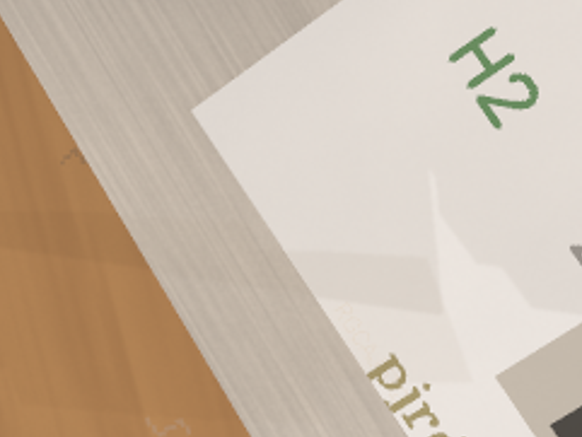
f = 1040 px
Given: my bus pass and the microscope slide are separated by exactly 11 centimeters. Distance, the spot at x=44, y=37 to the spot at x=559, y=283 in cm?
9.4 centimeters

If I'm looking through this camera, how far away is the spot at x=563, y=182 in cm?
15.7 centimeters

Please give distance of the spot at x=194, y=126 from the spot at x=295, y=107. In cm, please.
1.8 centimeters

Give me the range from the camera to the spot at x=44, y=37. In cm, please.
17.6 centimeters

